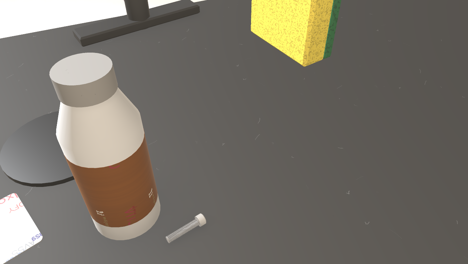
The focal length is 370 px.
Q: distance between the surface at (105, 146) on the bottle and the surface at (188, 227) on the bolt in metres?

Approx. 0.09 m.

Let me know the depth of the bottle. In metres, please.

Approx. 0.19 m.

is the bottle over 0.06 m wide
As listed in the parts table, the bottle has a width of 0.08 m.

Yes.

